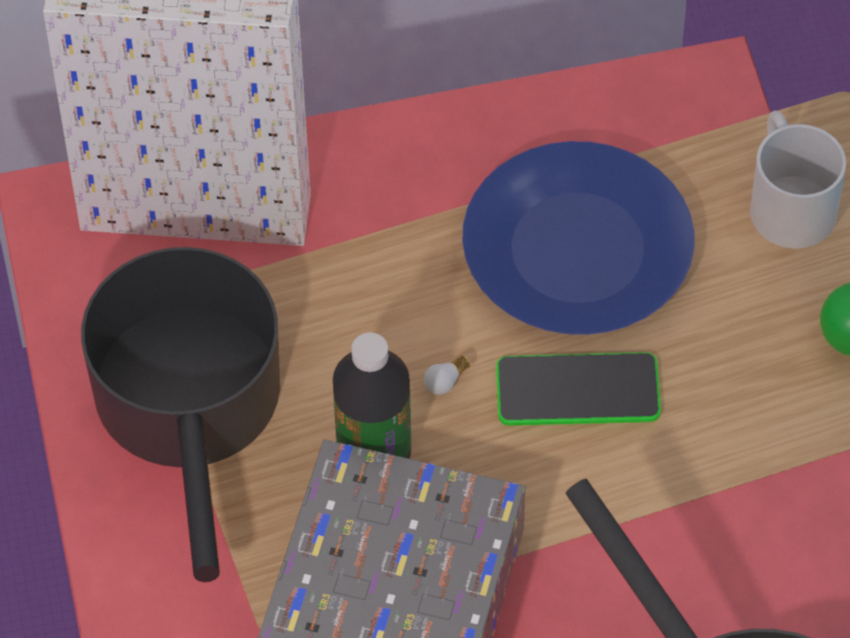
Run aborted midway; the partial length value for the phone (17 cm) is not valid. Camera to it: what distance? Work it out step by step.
True size ≈ 14.3 cm
Endpoints: (496, 391), (658, 386)
Apparent size = √((658 - 496)² + (391 - 386)²) = 162 px
Focal length ≈ 3380 px
Depth = focal length · true size / apparent size = 3380 · 14.3 / 162 = 298.4 cm
